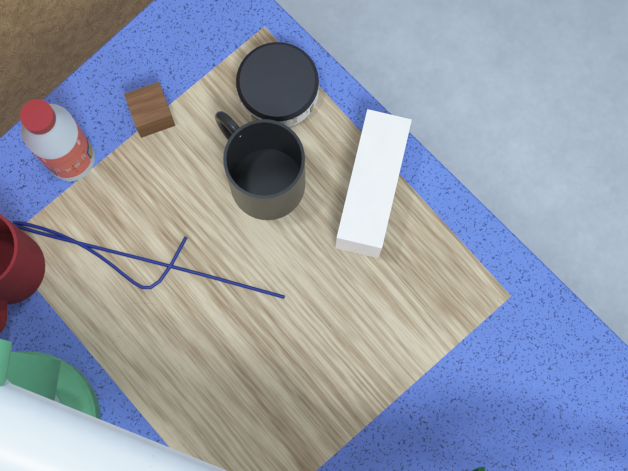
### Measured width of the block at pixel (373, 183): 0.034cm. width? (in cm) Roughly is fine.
Roughly 4cm. The 0.034cm figure must have the wrong number or unit.

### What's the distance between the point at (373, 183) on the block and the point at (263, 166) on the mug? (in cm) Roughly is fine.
About 13cm

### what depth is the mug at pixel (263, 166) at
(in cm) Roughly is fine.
About 119cm

